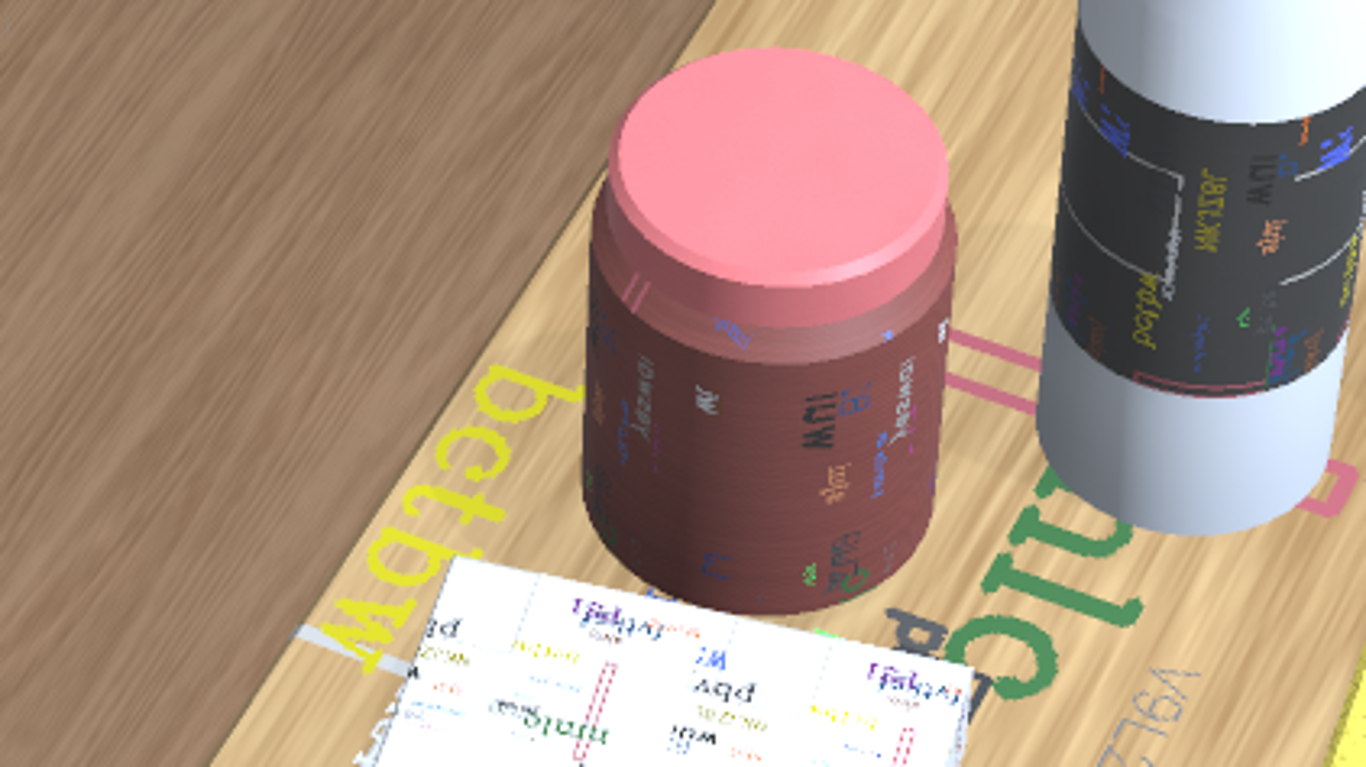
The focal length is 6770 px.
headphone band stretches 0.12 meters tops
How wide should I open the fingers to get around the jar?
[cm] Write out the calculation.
Depth ≈ 130.1 cm
Edges: (586, 325), (945, 339)
Apparent size = √((945 - 586)² + (339 - 325)²) = 359 px
Actual size = depth × apparent size / focal length = 130.1 × 359 / 6770 = 6.9 cm
